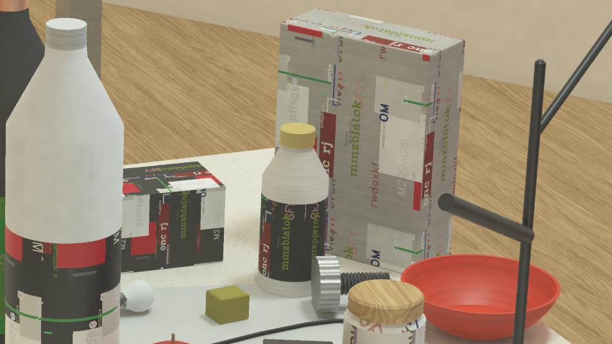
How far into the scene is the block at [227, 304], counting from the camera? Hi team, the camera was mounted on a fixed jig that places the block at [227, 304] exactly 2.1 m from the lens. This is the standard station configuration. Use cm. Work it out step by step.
Distance from the camera = 210.0 cm, as given
There's nothing to calculate: the depth is 210.0 cm.
